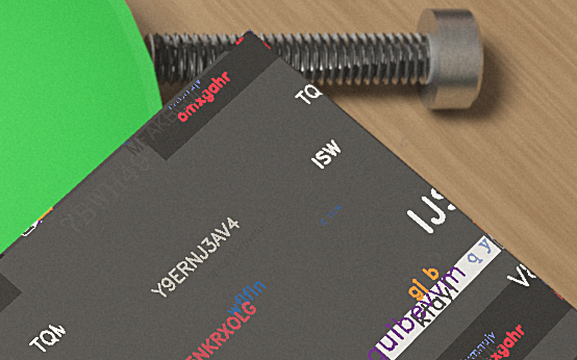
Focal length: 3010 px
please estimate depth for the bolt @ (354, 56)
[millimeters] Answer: 669 millimeters.
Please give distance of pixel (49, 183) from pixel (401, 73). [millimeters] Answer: 86 millimeters.
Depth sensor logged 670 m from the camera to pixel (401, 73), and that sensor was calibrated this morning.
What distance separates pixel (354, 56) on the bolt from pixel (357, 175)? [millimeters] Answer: 223 millimeters.
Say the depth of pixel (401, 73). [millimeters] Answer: I think there's been a mix-up: it looks like 673 millimeters, not 670 m.
